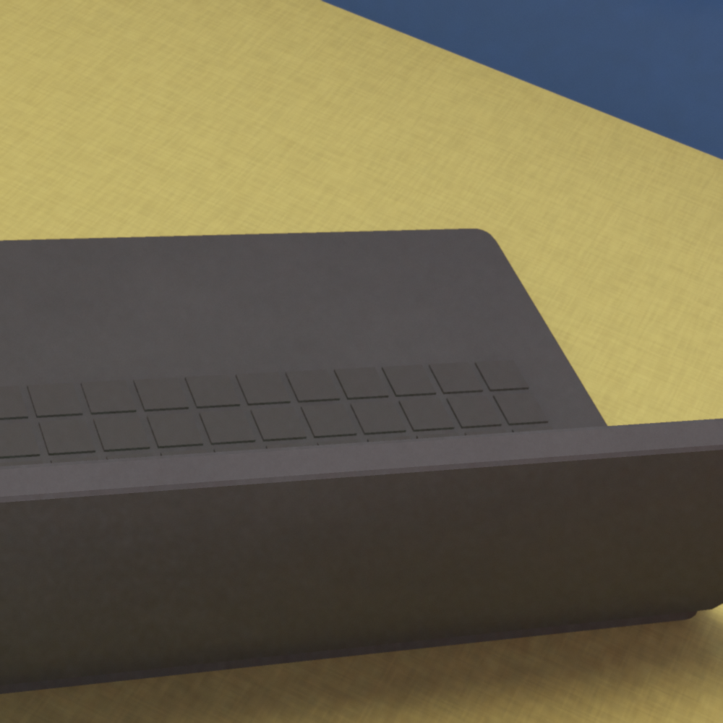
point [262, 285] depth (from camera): 79.8 cm
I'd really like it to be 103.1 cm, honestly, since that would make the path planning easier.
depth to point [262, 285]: 79.8 cm
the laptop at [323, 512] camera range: 49.9 cm
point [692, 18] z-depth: 93.8 cm
